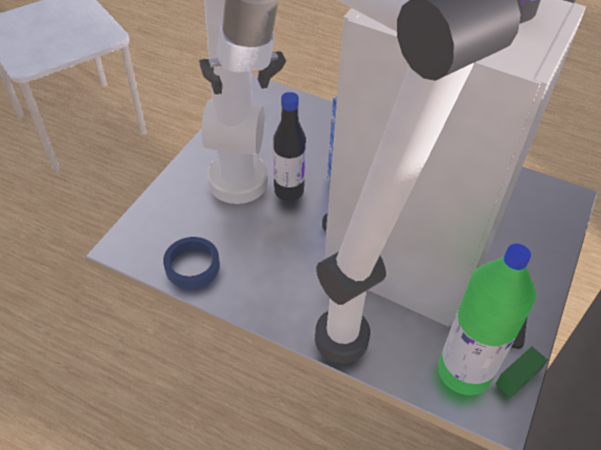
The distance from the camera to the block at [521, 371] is 1012 mm.
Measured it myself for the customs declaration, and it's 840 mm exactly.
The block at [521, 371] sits 840 mm from the camera.
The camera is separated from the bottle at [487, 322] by 718 mm.
